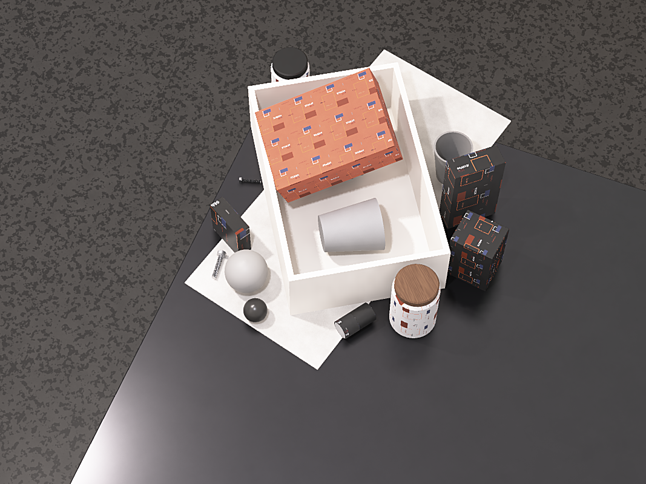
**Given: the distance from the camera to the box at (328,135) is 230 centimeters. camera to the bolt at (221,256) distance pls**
about 236 centimeters

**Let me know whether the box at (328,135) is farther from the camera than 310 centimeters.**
no

